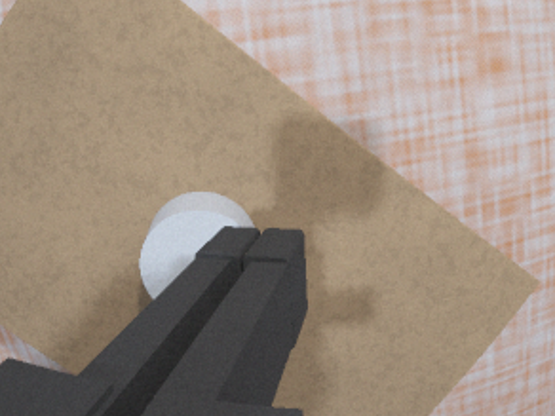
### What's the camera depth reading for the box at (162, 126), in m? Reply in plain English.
I'd say 0.174 meters.

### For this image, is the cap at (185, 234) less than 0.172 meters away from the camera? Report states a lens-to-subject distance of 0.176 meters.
No.

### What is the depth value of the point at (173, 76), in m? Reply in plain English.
It's 0.182 meters away.

